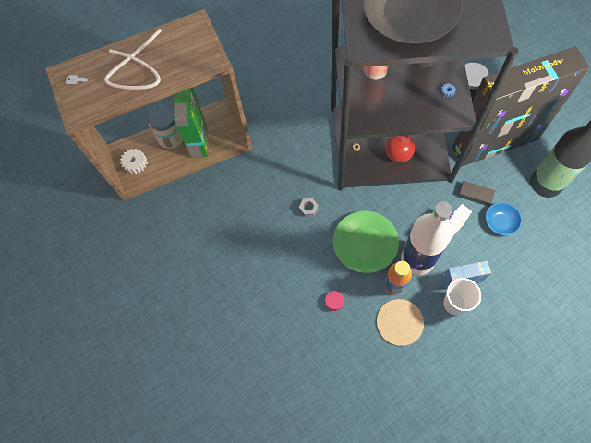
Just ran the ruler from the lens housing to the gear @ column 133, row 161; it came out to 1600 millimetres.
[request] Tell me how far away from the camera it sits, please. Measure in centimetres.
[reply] 160
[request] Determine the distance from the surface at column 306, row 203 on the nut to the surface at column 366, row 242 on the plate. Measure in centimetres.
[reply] 19.1
